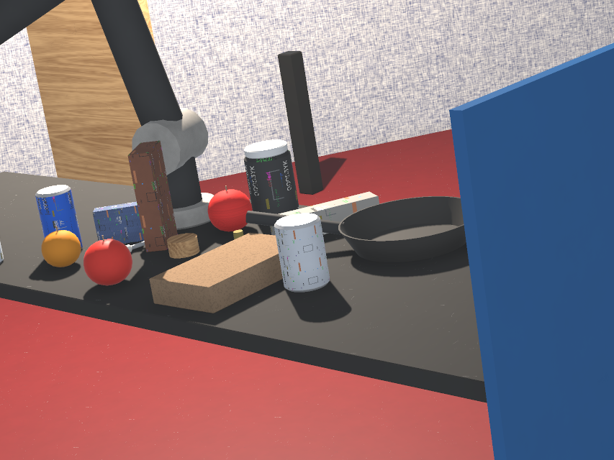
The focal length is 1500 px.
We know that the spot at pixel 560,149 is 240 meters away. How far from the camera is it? Roughly 1.94 meters. The 240 meters figure must have the wrong number or unit.
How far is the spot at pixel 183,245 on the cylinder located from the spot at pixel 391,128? 3.45 meters.
